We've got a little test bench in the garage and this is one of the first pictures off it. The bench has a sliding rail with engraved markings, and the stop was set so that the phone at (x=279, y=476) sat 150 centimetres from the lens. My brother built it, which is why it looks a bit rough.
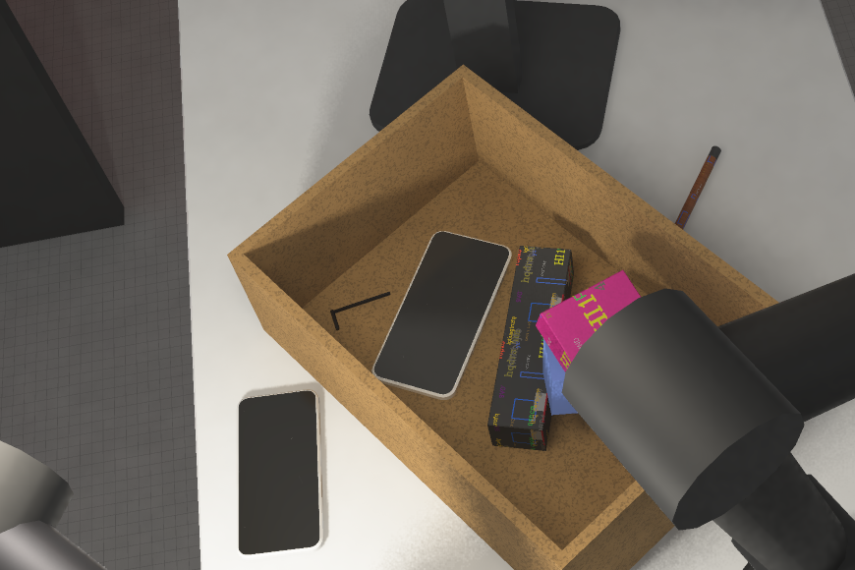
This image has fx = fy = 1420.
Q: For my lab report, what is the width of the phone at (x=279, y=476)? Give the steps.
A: Depth ≈ 150.0 cm, as given
Edge pixels: (237, 476), (321, 473)
Size in pixels = √((321 - 237)² + (476 - 473)²) = 84 px
Physical size = depth · size in pixels / focal length = 150.0 · 84 / 1420 = 8.9 cm
